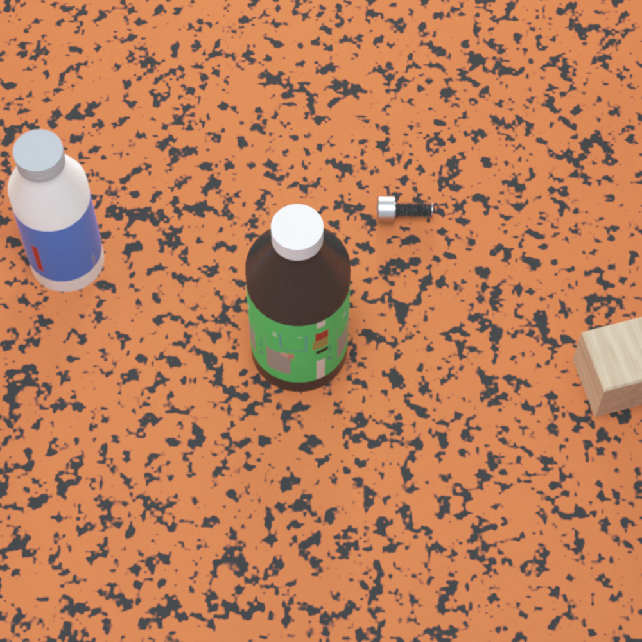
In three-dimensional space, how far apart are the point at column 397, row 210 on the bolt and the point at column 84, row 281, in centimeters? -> 21.5
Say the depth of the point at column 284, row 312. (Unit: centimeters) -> 100.3
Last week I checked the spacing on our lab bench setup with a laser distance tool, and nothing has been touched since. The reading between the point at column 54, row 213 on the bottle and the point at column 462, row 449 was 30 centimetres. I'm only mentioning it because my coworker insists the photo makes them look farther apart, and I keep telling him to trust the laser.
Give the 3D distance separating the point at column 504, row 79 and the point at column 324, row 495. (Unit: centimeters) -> 34.5
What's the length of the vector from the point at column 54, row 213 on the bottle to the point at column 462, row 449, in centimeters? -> 30
